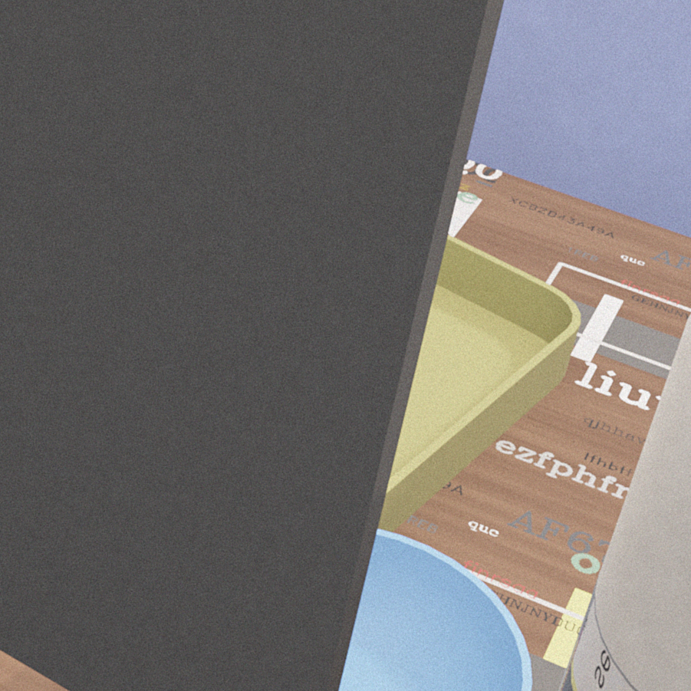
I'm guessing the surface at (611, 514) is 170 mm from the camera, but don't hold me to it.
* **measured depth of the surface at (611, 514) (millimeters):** 692
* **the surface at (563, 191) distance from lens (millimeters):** 1154
